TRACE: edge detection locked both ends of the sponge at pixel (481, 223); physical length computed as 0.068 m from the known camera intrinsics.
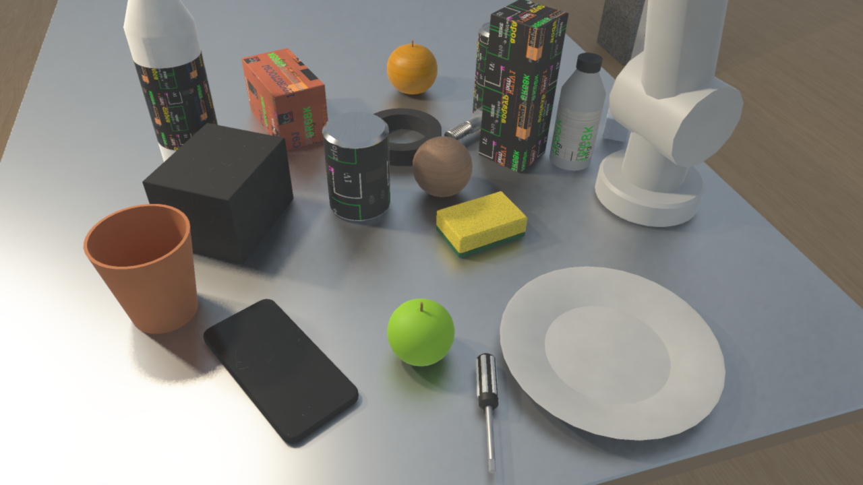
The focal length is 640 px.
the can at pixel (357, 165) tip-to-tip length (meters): 0.091
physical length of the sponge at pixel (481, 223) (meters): 0.068
